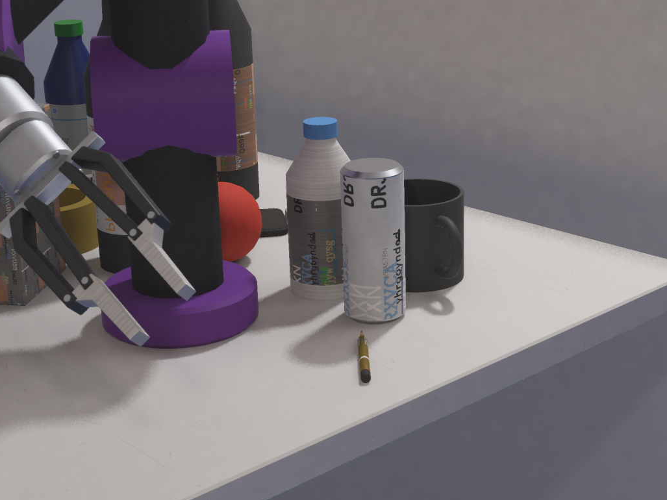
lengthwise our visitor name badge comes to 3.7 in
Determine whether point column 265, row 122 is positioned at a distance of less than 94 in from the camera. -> Yes
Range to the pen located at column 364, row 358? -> Approximately 42.7 in
